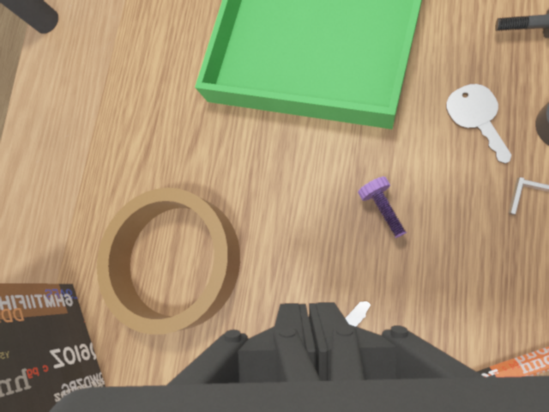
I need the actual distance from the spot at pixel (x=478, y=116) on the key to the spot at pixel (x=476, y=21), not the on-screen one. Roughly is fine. 0.07 m
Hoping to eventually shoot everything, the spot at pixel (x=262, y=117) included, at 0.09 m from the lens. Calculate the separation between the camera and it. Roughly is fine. 0.27 m
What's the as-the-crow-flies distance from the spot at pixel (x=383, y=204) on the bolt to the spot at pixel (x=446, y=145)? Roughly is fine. 0.06 m
